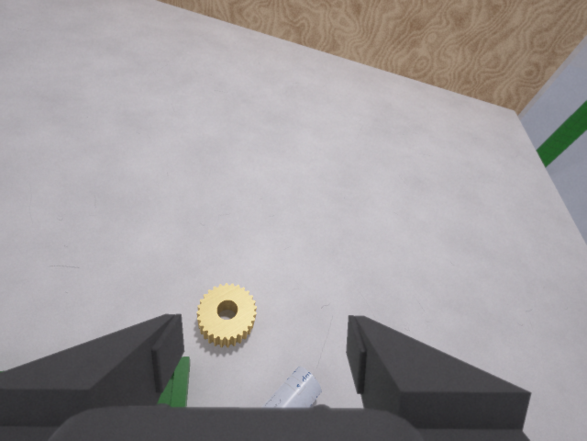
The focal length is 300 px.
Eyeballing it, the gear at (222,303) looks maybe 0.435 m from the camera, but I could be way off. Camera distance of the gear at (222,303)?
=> 0.212 m.
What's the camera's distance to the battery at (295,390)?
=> 0.179 m.
